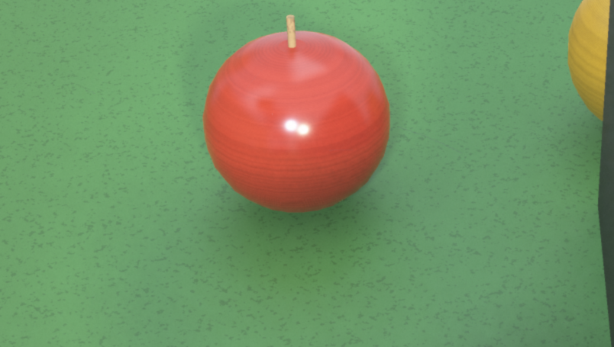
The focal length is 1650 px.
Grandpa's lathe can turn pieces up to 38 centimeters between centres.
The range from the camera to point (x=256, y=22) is 64.1 centimeters.
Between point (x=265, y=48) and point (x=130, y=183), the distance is 7.3 centimeters.
